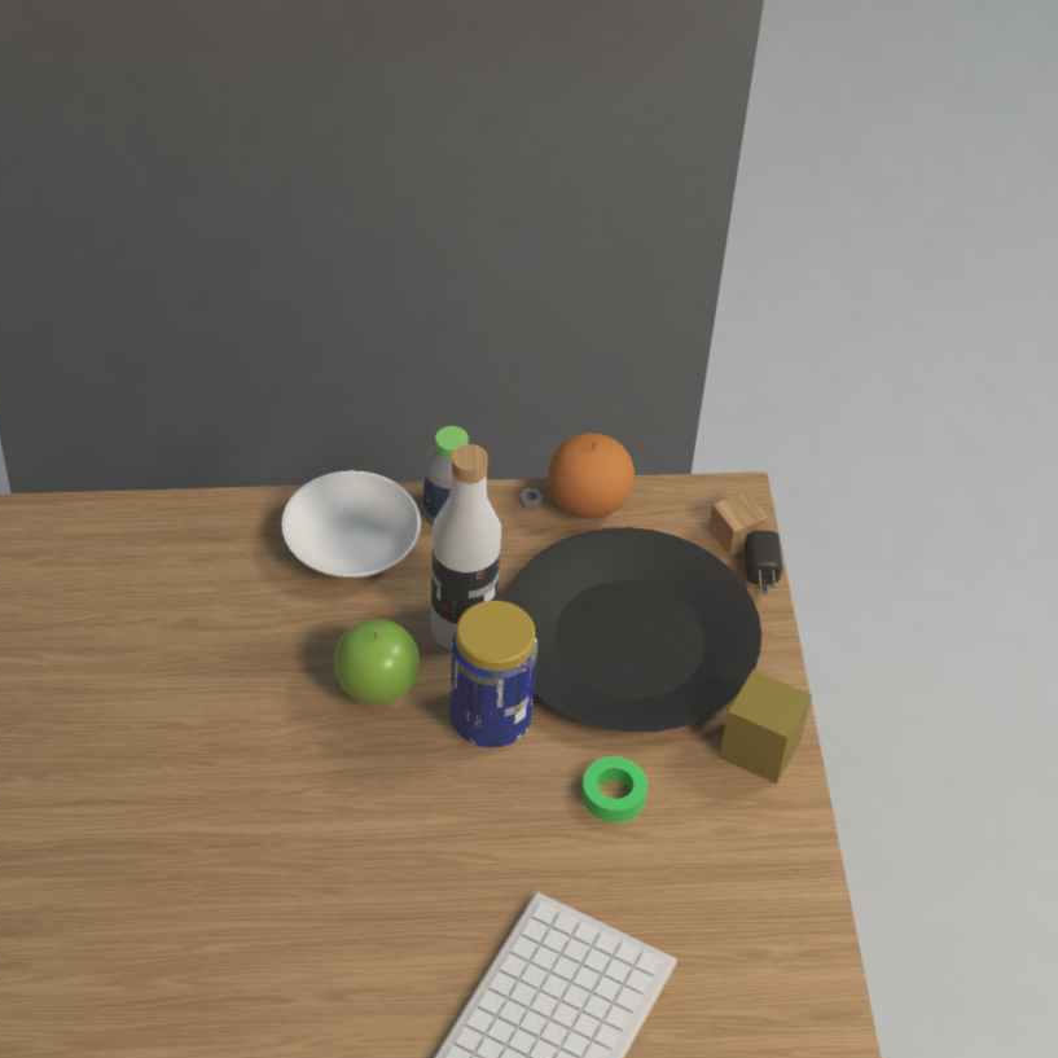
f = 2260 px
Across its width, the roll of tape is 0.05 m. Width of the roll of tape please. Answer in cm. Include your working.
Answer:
Real span = 5.0 cm (your figure)
There's nothing to calculate: the width is 5.0 cm.
